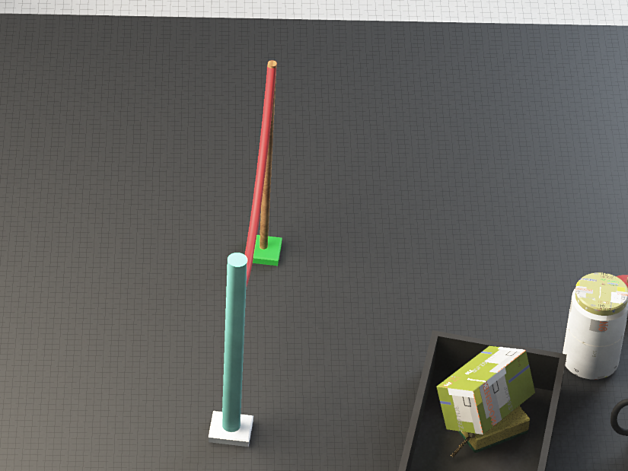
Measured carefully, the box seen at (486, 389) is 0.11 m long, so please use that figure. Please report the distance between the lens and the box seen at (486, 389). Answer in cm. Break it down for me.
True span = 11.0 cm (given)
Edges: (444, 422), (527, 358)
Span in the image = sqrt((527 - 444)^2 + (422 - 358)^2) = 105 px
Focal length ≈ 2730 px
Distance from the camera = focal length * true span / span in the image = 2730 * 11.0 / 105 = 286.0 cm
